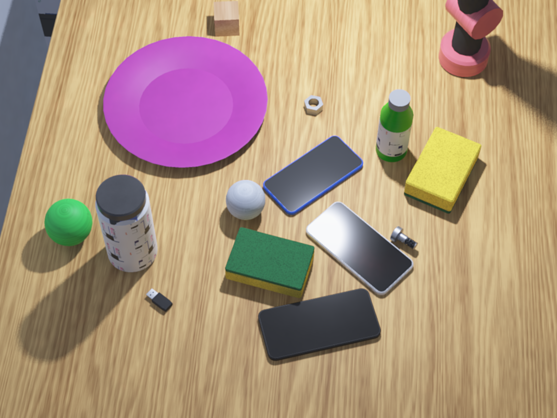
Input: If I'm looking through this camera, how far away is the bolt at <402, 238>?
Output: 1.53 m
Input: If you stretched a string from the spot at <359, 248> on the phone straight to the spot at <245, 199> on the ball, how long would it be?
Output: 0.17 m
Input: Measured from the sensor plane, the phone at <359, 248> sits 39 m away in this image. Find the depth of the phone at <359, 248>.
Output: That 39 m doesn't fit this picture. I'd estimate 1.53 m.
